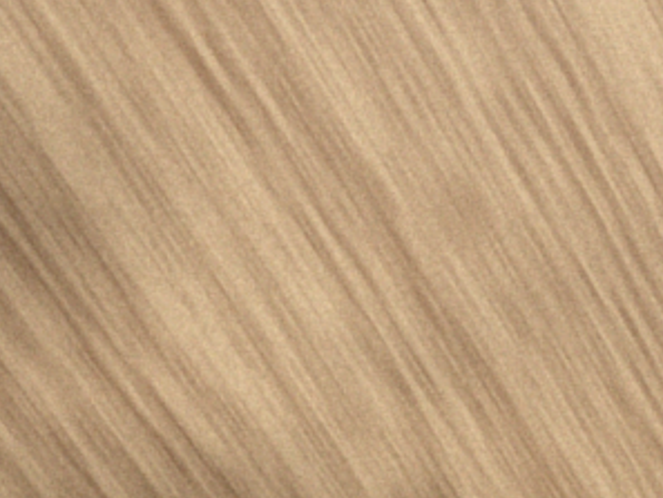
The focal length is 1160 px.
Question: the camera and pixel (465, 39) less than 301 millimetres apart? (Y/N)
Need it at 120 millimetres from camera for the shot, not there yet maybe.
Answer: Y

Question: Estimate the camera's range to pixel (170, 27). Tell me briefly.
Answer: Pixel (170, 27) is at a depth of 228 millimetres.

